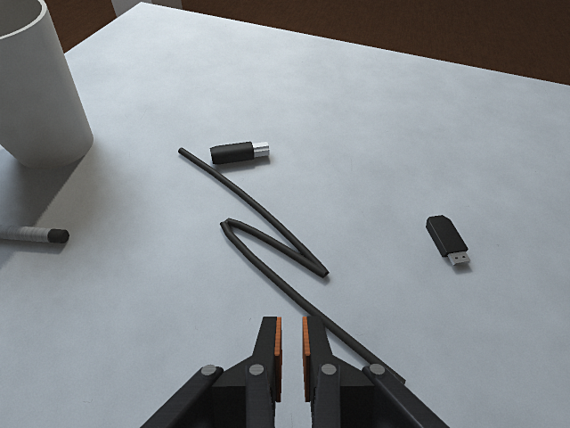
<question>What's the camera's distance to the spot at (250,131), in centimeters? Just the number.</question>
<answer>32.3</answer>
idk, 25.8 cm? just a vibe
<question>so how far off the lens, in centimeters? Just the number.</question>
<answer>32.3</answer>
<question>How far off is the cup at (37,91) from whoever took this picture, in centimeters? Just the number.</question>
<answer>22.4</answer>
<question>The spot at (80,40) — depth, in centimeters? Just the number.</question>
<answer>214.2</answer>
